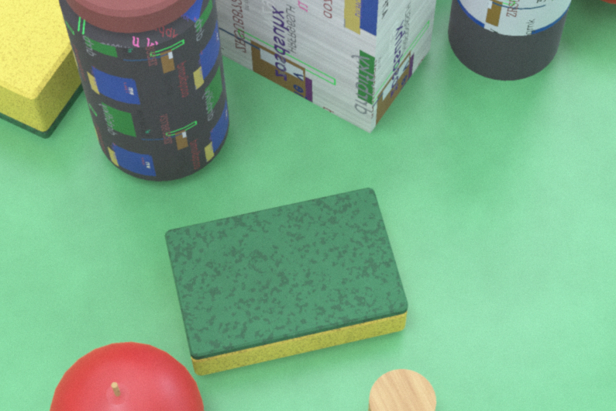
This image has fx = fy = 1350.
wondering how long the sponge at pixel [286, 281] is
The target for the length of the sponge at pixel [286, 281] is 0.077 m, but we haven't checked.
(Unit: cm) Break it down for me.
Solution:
Distance from the camera ~ 62.8 cm
Edge pixels: (180, 303), (393, 257)
Size in pixels = sqrt((393 - 180)**2 + (303 - 257)**2) = 218 px
Actual size = distance from the camera * size in pixels / focal length = 62.8 * 218 / 1350 = 10.1 cm
